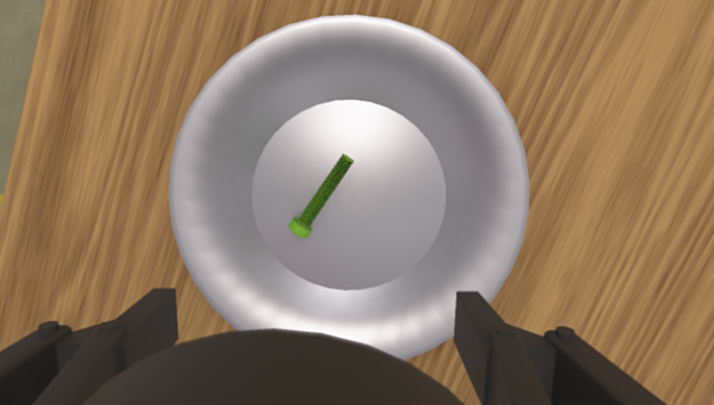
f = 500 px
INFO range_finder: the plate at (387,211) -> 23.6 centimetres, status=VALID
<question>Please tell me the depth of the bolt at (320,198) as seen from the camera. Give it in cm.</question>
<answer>22.6 centimetres.</answer>
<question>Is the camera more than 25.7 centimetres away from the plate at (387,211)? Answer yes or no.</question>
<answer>No.</answer>
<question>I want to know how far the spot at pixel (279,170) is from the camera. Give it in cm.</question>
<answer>23.2 centimetres.</answer>
